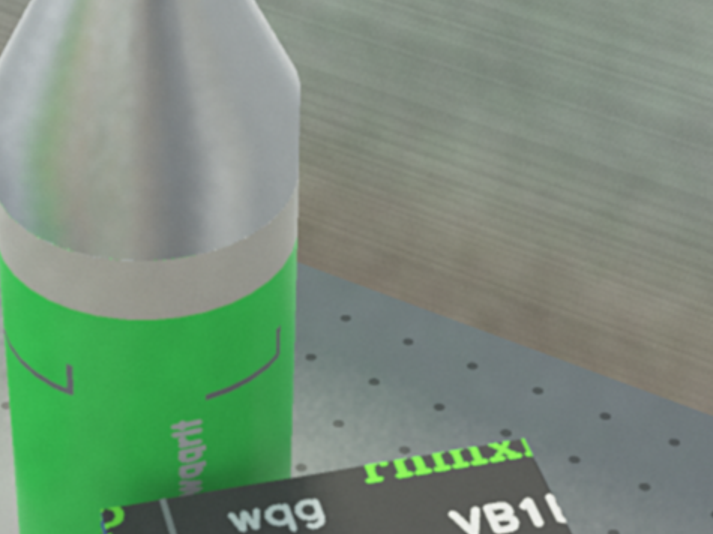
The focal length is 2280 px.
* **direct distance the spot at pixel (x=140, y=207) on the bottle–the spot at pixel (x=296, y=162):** 0.044 meters.
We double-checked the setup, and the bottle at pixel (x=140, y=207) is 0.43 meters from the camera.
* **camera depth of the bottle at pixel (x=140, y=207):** 0.43 meters.
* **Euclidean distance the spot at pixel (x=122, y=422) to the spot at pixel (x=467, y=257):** 0.233 meters.
